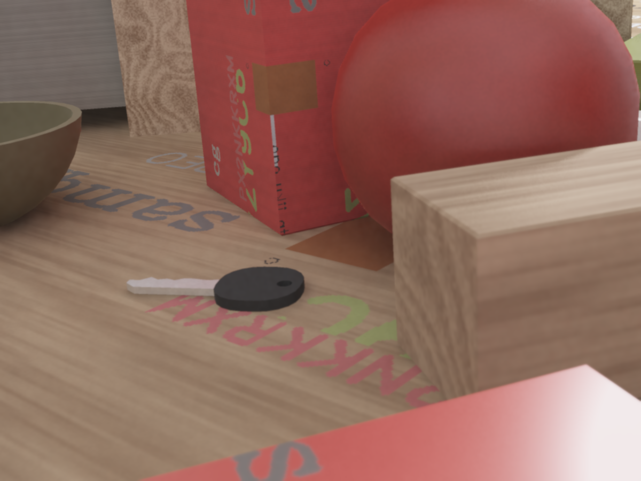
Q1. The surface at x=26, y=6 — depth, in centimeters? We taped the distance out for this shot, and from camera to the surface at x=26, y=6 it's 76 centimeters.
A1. 76 centimeters

